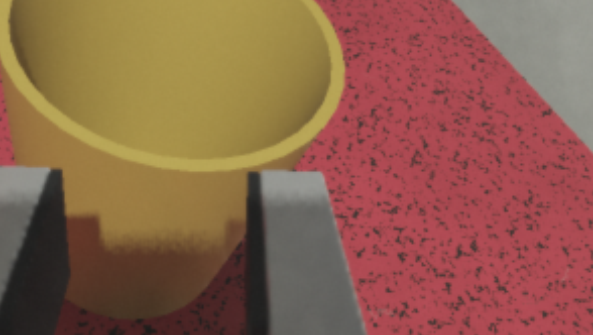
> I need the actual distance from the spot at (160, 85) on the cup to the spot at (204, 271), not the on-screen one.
around 5.5 cm
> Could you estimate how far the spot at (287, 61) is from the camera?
around 22.2 cm
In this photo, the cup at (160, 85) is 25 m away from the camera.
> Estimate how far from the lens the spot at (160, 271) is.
around 21.1 cm
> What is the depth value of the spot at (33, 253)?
around 10.8 cm
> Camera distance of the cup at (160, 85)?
25 m can't be right. It looks like about 24.6 cm.
